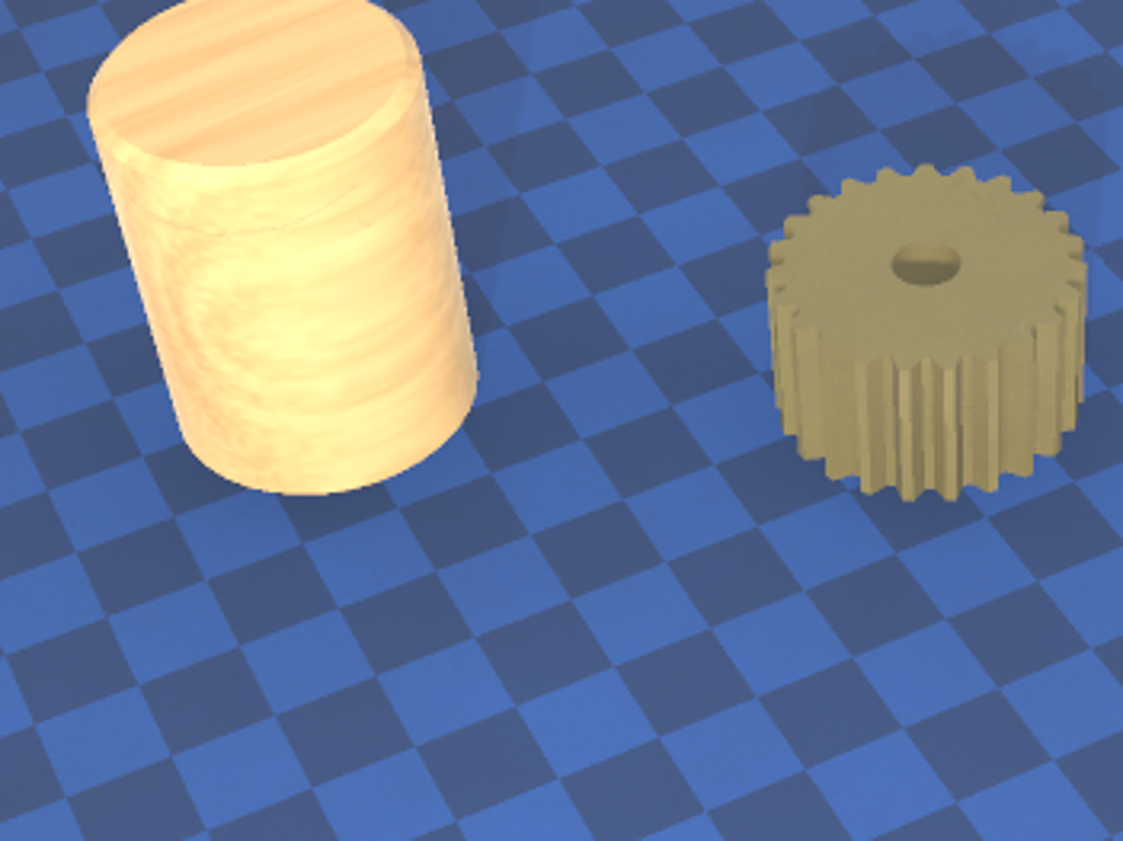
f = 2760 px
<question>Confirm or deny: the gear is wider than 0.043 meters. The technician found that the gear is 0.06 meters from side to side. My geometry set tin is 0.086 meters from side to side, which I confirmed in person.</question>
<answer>yes</answer>
